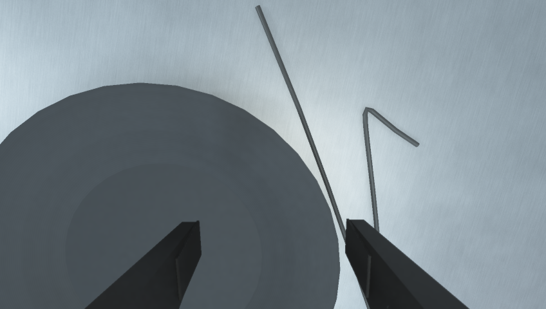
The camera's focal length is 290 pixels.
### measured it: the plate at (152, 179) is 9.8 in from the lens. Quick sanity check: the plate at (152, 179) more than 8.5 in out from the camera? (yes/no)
Yes

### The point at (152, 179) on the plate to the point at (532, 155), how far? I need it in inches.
13.2

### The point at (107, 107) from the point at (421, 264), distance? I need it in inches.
11.9

